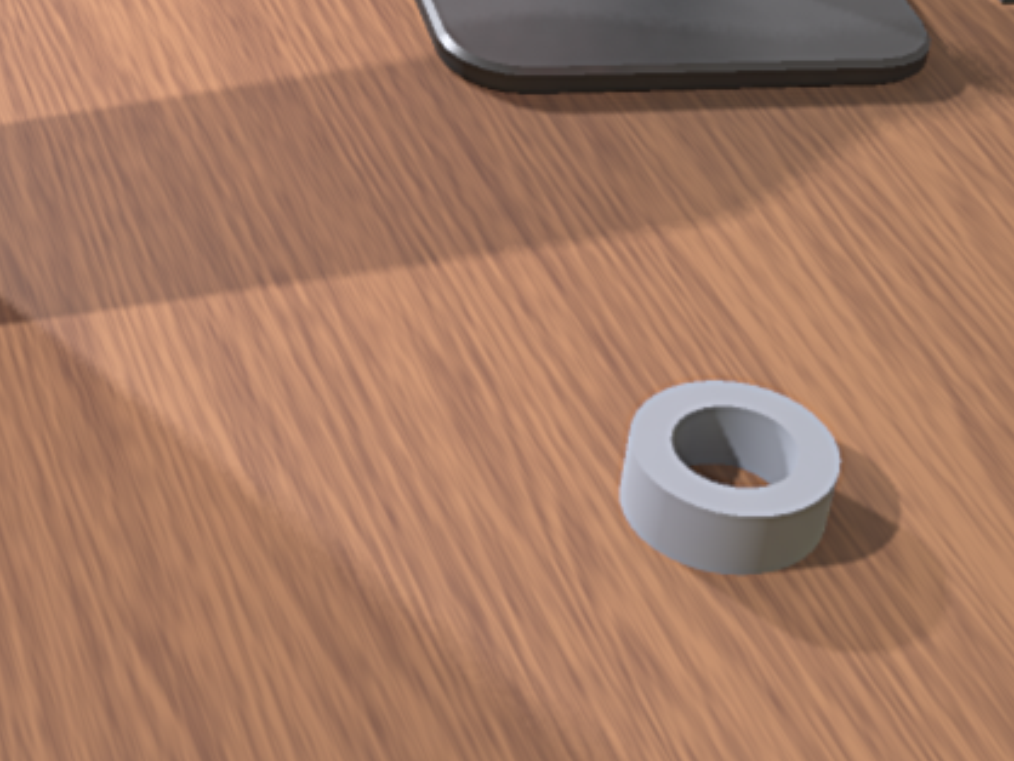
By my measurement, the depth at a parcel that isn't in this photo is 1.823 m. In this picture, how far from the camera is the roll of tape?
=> The distance between the lens and the roll of tape is 0.524 m.
